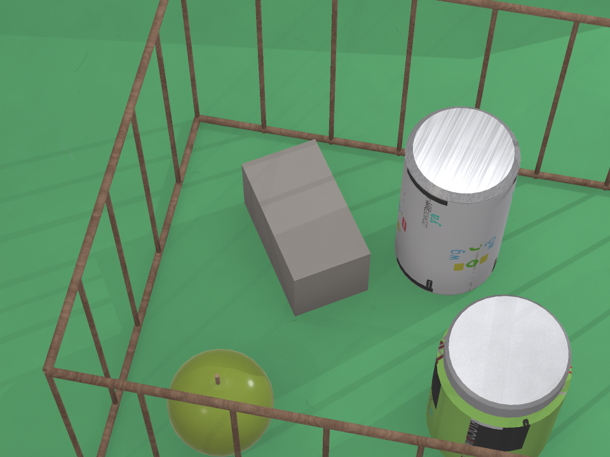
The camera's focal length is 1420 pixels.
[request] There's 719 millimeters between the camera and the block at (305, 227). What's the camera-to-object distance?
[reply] 719 millimeters
